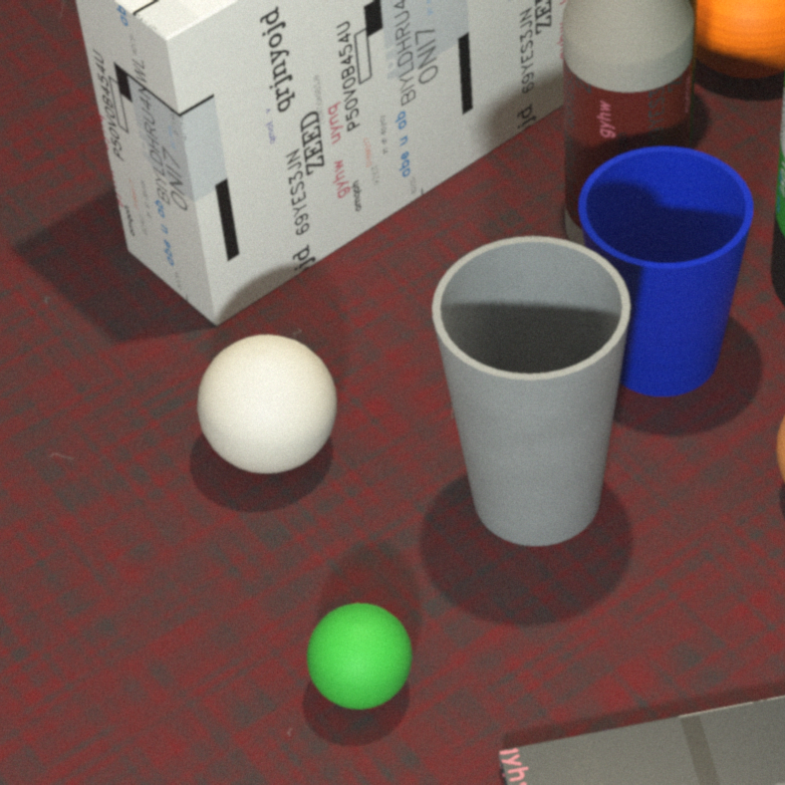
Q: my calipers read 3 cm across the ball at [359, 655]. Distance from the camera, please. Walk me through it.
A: Physical span = 3.0 cm (as stated)
Edges: (307, 656), (411, 656)
Span in the image = 411 - 307 = 104 px
Focal length ≈ 2370 px
Distance = focal length * physical span / span in the image = 2370 * 3.0 / 104 = 68.4 cm
